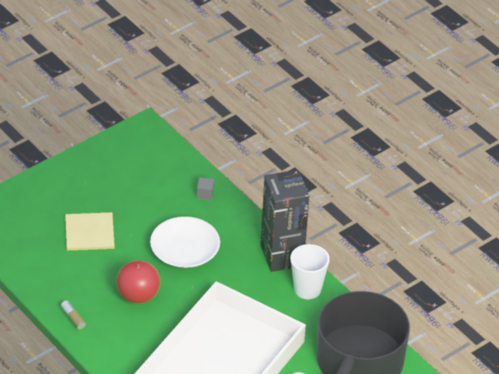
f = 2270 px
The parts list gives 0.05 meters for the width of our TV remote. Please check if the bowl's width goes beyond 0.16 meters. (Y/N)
N.

